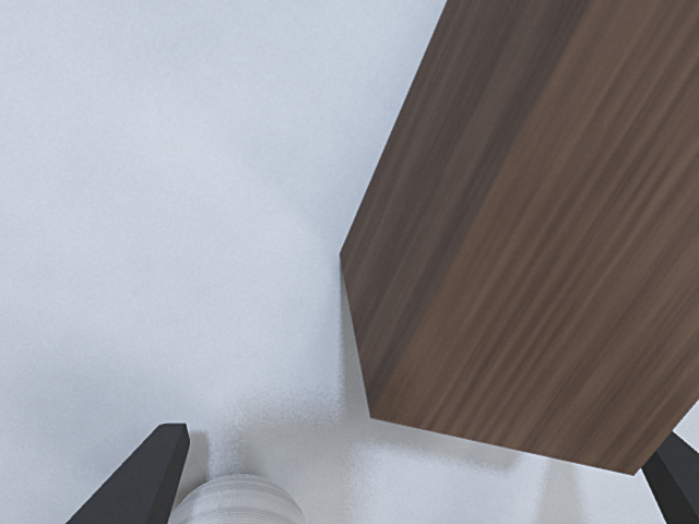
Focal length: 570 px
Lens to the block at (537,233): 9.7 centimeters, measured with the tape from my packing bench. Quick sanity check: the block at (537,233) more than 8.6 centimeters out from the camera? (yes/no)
Yes
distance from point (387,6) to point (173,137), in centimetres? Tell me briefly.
6.6 centimeters
